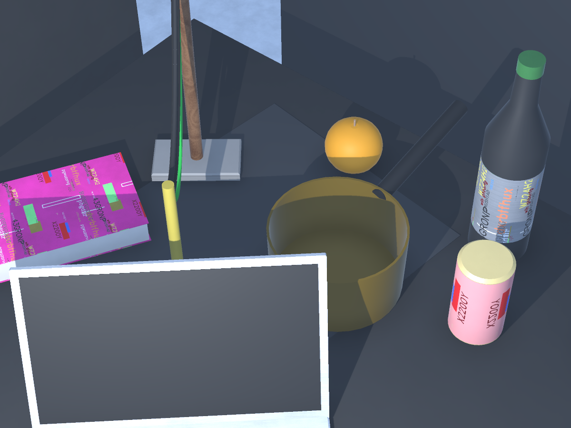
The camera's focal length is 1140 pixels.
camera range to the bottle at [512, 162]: 130.2 cm
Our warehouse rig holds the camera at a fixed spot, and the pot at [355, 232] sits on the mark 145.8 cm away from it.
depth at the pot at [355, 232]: 145.8 cm
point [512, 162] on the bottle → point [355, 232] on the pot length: 24.7 cm
